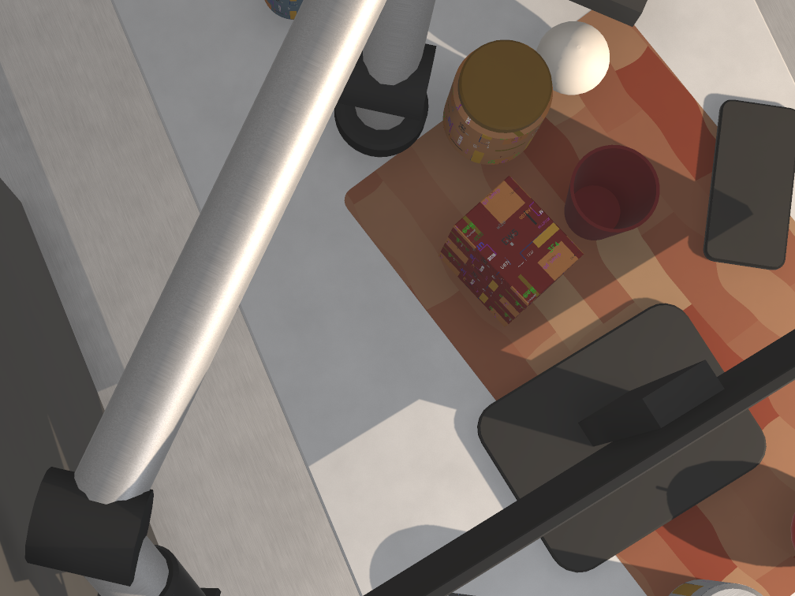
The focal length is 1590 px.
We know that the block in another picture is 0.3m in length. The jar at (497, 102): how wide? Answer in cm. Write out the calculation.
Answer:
Depth ≈ 135.1 cm
Edges: (453, 80), (540, 123)
Size in pixels = √((540 − 453)² + (123 − 80)²) = 97 px
True size = depth × size in pixels ÷ focal length = 135.1 × 97 ÷ 1590 = 8.2 cm
